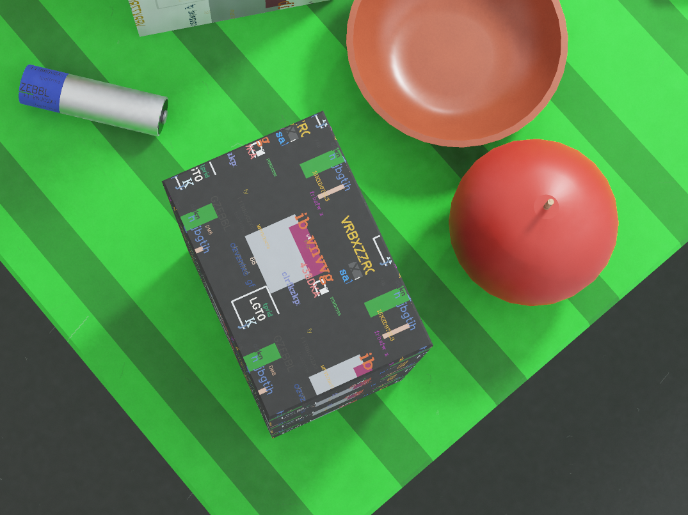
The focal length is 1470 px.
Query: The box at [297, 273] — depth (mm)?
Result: 516mm
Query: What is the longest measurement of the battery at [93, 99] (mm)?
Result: 67mm
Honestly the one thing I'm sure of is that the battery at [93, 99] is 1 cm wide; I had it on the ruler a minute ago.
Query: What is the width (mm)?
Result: 10mm
